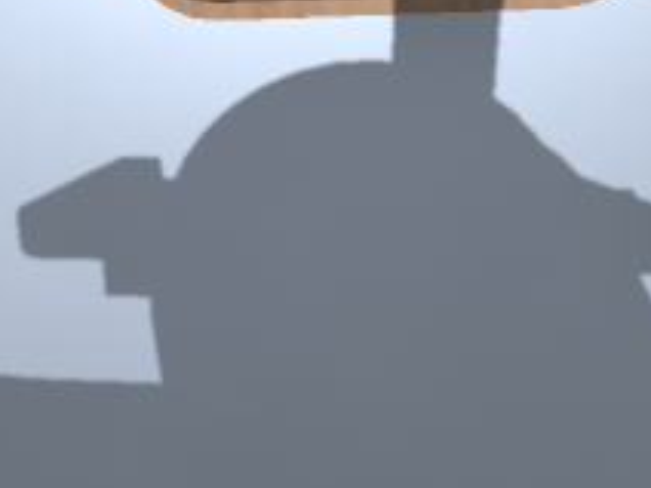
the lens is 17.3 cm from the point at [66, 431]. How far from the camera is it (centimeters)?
17.3 cm

